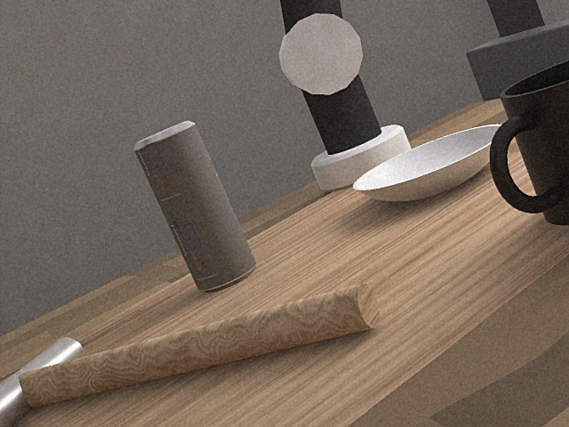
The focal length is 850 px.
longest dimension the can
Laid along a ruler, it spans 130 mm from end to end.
130 mm.

